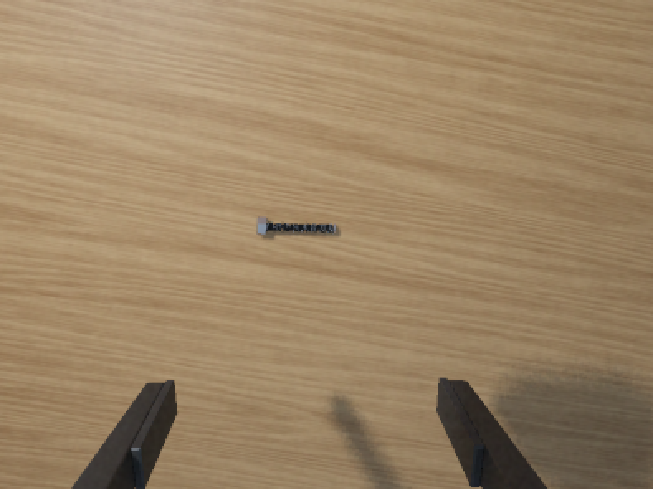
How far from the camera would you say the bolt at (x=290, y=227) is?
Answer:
22 cm
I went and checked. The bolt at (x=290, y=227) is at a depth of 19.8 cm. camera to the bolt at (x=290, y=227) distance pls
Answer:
19.8 cm
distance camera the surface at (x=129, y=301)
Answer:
20.9 cm
